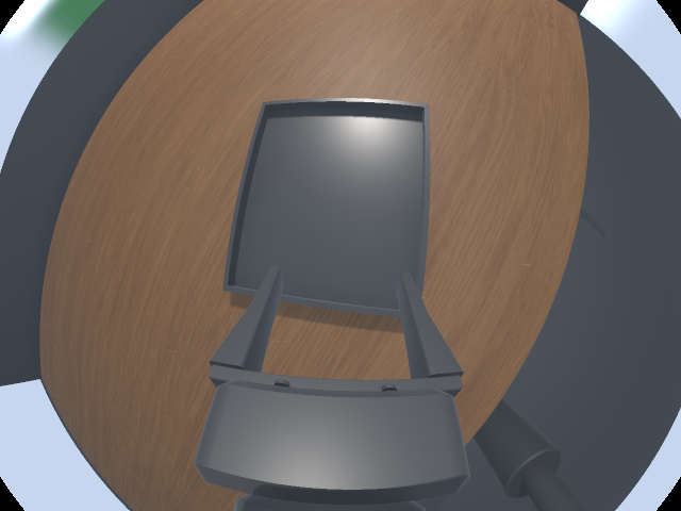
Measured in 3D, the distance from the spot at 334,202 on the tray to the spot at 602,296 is 179.8 cm.
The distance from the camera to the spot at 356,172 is 24.8 cm.
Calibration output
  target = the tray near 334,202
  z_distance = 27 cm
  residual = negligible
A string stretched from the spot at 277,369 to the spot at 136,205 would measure 34.7 cm.
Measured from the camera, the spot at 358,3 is 31.1 cm away.
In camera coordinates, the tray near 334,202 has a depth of 27 cm.
